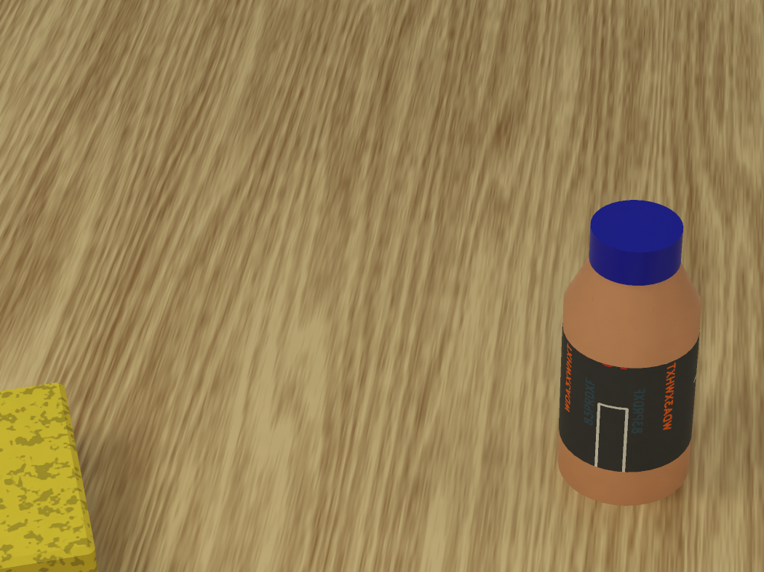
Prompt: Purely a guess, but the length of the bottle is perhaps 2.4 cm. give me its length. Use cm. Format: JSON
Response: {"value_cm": 10.7}

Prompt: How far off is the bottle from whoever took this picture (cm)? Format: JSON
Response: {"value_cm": 75.5}

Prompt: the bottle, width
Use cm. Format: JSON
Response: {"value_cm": 4.4}

